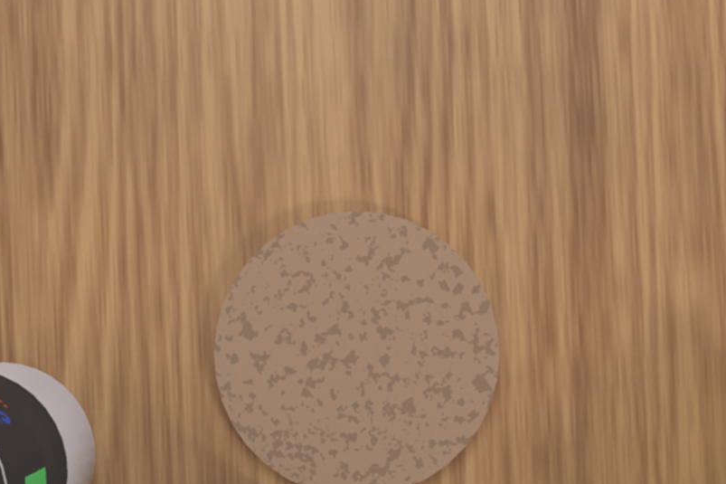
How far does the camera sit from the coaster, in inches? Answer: About 17.1in
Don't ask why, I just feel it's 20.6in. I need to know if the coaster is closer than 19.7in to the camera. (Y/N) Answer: Y
